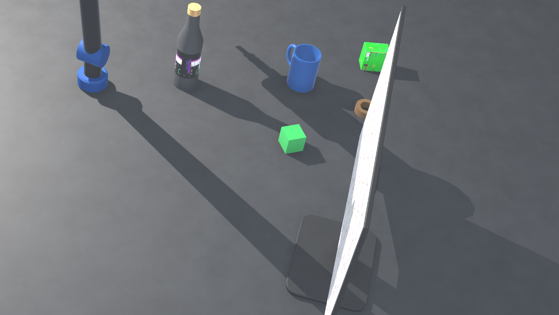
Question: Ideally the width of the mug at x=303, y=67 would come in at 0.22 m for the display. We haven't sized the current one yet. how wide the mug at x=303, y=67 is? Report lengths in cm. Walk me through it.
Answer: Depth ≈ 219.1 cm
Edge pixels: (289, 68), (318, 68)
Size in pixels = 318 - 289 = 29 px
Focal length ≈ 890 px
True size = depth * size in pixels / focal length = 219.1 * 29 / 890 = 7.1 cm
